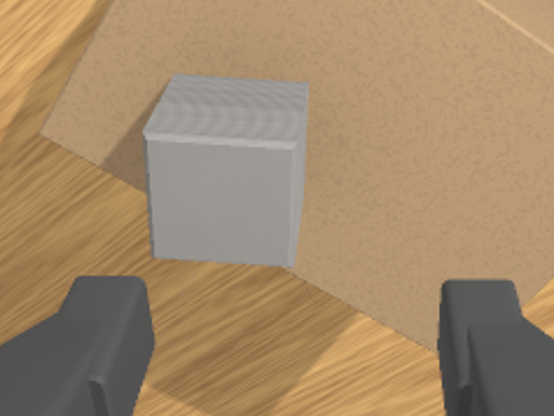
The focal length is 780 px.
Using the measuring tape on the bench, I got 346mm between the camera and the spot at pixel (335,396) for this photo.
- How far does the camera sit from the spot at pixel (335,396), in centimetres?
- 34.6 centimetres.
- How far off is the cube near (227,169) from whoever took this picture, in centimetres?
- Approx. 16.2 centimetres.
